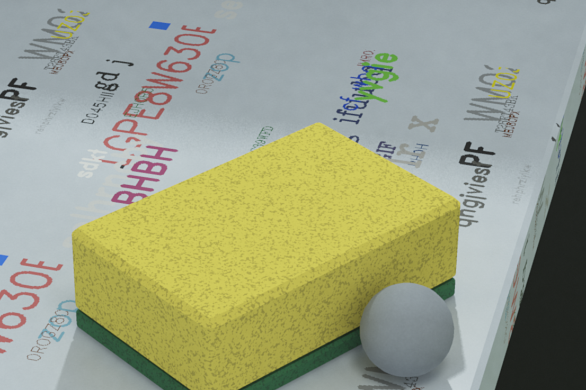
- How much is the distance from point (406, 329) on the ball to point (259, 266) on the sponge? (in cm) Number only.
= 4.4
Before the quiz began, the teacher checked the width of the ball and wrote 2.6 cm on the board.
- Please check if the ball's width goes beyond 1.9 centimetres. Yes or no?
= yes
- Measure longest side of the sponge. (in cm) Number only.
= 10.9
